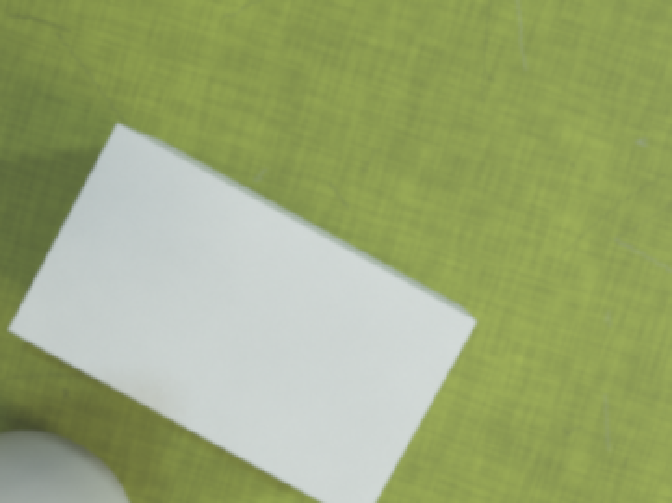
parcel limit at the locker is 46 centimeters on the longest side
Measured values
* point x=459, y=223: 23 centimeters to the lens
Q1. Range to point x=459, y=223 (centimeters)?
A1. 23 cm

